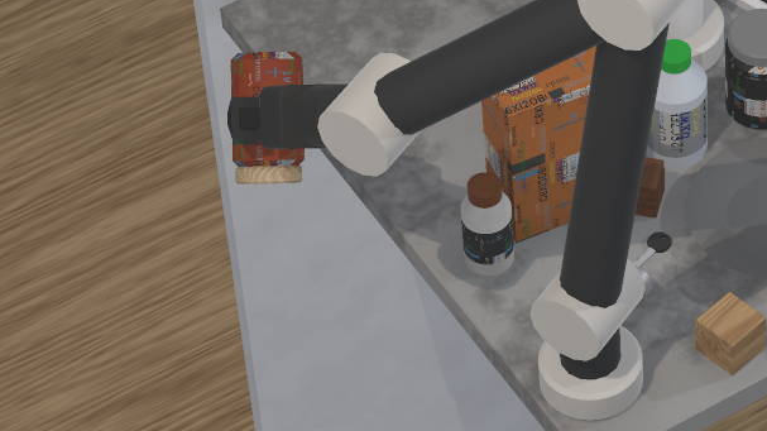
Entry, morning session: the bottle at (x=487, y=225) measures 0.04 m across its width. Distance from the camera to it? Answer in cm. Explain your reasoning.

Real size ≈ 4.0 cm (your figure)
Edges: (461, 225), (512, 222)
Size in pixels = √((512 − 461)² + (225 − 222)²) = 51 px
Focal length ≈ 3910 px
Depth = focal length × real size / size in pixels = 3910 × 4.0 / 51 = 306.7 cm
